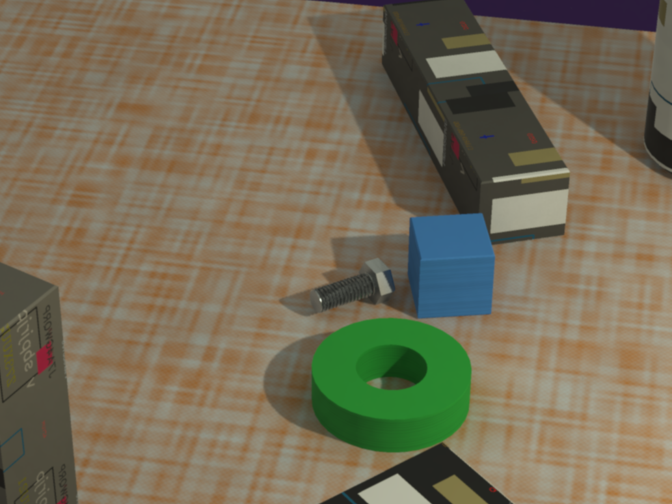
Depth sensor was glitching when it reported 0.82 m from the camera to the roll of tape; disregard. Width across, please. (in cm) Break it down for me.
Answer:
Distance from the camera ≈ 87.2 cm
Endpoints: (311, 385), (470, 385)
Size in the image = 470 - 311 = 159 px
Focal length ≈ 1980 px
Physical size = distance from the camera * size in the image / focal length = 87.2 * 159 / 1980 = 7.0 cm
